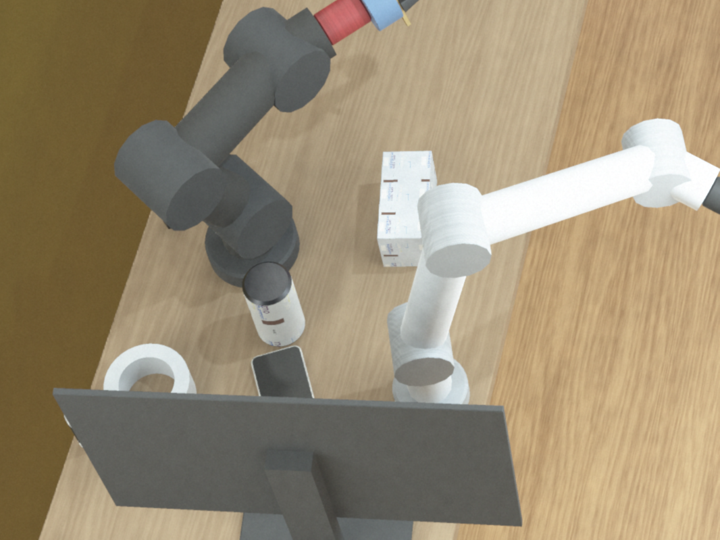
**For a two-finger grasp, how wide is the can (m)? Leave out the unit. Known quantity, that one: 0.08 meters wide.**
0.08

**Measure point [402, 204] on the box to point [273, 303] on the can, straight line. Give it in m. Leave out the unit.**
0.29

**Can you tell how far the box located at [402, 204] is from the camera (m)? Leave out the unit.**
3.52

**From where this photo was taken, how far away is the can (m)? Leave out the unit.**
3.41

